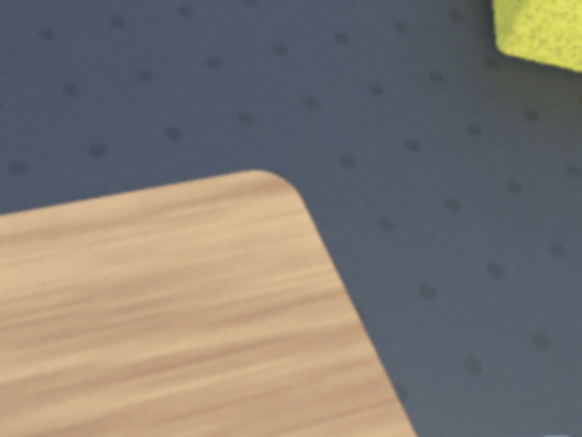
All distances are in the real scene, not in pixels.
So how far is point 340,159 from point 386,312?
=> Approximately 5.2 centimetres
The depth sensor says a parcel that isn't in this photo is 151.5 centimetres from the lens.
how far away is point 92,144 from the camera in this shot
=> Approximately 28.4 centimetres
